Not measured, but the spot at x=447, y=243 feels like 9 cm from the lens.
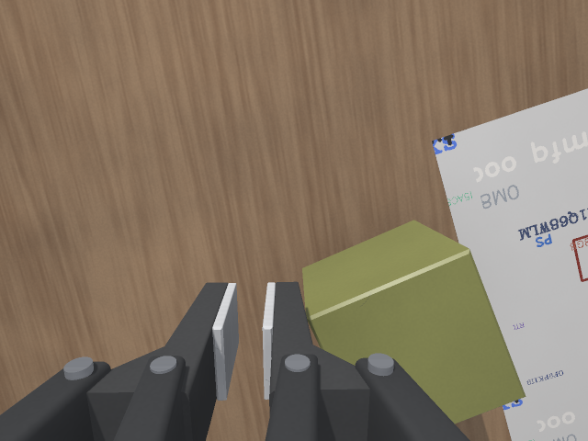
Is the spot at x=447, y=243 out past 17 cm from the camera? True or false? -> False.
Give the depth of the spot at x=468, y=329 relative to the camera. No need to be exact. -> 11 cm from the camera.
